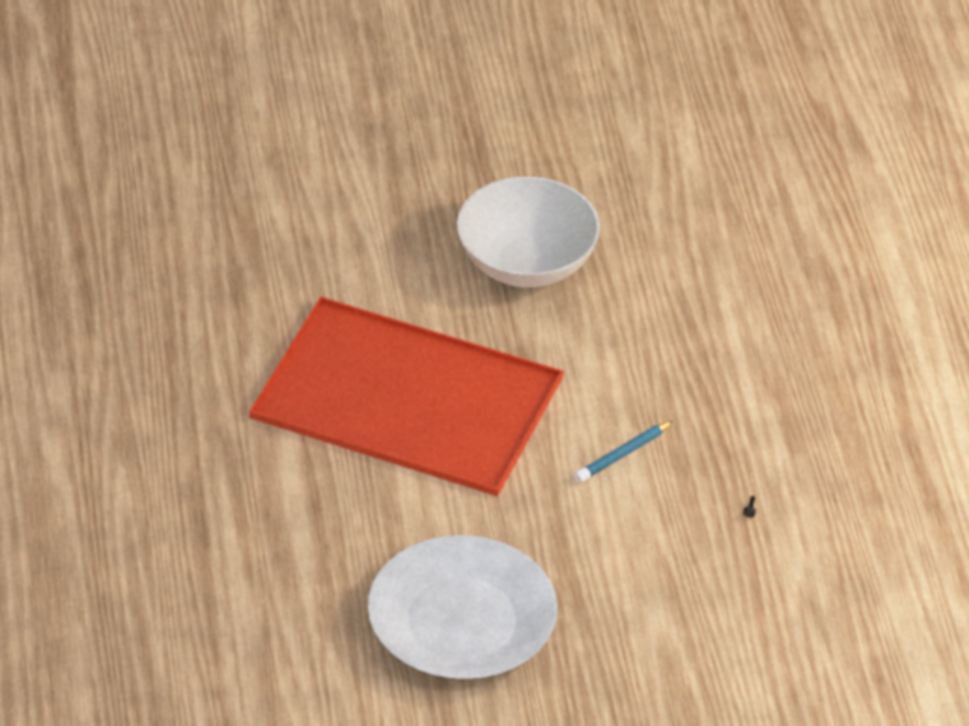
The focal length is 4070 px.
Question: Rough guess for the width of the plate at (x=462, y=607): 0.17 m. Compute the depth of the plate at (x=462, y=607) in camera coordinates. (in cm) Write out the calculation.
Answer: True size ≈ 20.1 cm
Edges: (368, 607), (556, 607)
Apparent size = 556 - 368 = 188 px
Depth = focal length * true size / apparent size = 4070 * 20.1 / 188 = 435.1 cm
